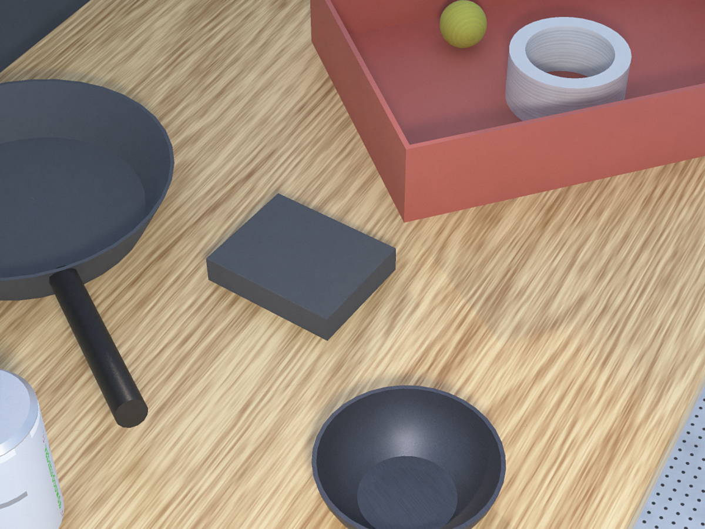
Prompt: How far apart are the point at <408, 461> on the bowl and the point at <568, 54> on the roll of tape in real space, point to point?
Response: 46.1 centimeters

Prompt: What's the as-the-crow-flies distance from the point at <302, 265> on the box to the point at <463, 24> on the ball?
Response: 32.4 centimeters

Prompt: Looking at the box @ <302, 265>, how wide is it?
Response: 11.5 centimeters

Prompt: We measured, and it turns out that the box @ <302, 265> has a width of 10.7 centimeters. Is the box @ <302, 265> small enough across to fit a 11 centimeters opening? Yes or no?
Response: Yes

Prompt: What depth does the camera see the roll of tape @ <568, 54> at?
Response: 112.8 centimeters

